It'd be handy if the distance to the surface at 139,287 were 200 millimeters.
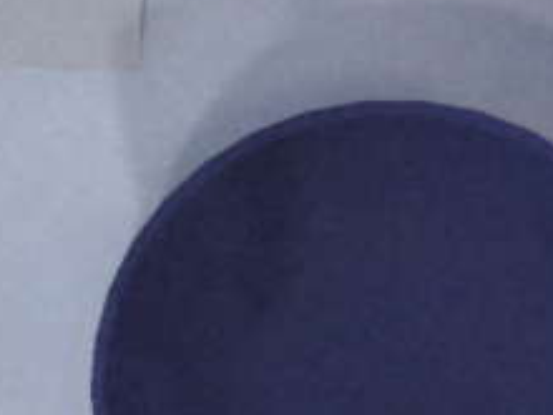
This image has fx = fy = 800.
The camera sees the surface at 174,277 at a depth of 170 millimeters.
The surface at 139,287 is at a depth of 165 millimeters.
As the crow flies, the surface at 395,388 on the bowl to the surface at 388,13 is 86 millimeters.
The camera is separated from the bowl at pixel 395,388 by 179 millimeters.
